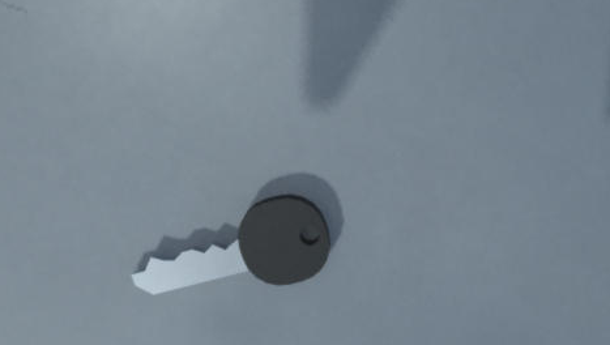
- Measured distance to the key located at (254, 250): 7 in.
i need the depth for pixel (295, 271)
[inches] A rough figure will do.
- That's 7 in.
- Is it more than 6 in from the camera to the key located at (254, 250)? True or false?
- True.
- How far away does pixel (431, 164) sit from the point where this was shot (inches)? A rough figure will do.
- It's 7 in away.
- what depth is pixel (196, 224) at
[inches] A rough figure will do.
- 7 in.
